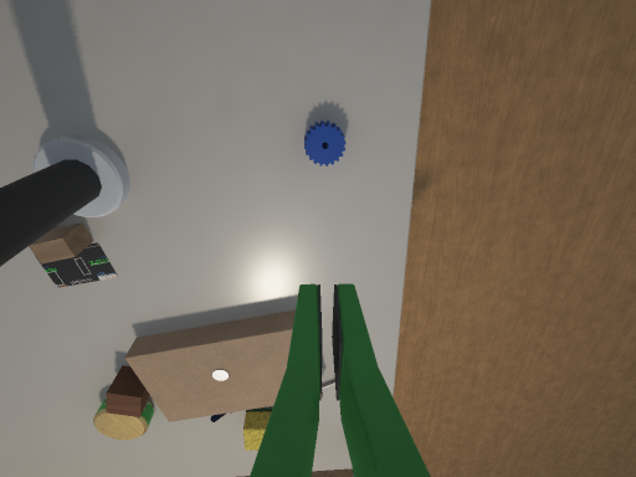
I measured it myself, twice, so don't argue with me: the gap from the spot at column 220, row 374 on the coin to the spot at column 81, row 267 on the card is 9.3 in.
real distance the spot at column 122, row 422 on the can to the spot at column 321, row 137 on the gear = 21.7 in
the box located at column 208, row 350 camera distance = 18 in
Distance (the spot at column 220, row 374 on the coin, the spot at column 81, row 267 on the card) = 9.3 in
